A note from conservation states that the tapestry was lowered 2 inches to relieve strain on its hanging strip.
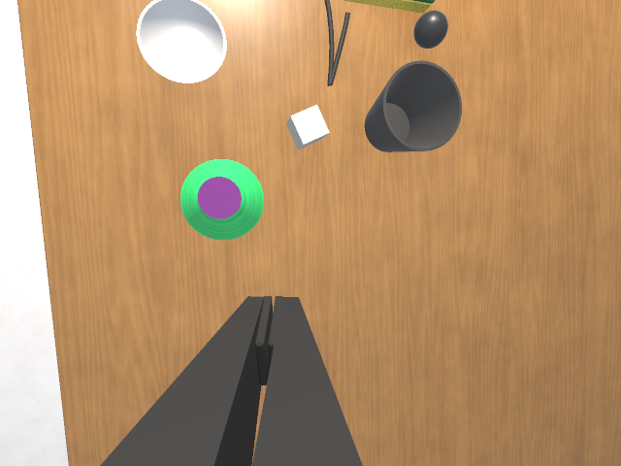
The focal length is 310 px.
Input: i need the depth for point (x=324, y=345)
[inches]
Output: Roughly 16 inches
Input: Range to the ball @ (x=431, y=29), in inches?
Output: Roughly 15 inches
